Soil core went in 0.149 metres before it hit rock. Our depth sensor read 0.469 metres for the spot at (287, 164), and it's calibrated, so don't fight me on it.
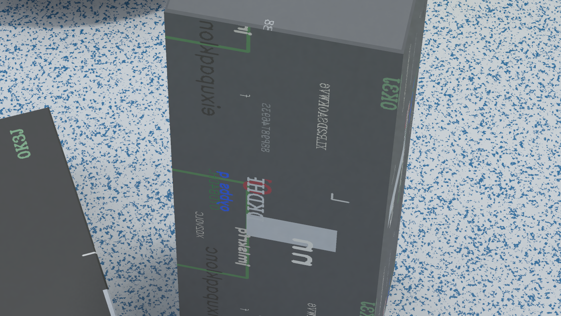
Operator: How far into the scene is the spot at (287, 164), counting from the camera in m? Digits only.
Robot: 0.469
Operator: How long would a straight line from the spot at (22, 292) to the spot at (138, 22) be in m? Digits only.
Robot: 0.148
